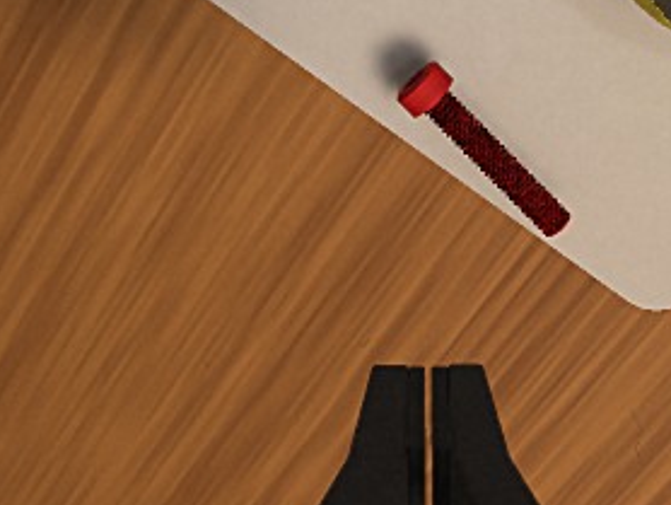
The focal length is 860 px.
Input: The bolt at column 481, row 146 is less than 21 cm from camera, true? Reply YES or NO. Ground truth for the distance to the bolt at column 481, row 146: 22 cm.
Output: NO
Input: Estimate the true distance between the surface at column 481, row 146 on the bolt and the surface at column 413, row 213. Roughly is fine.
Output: 3 cm
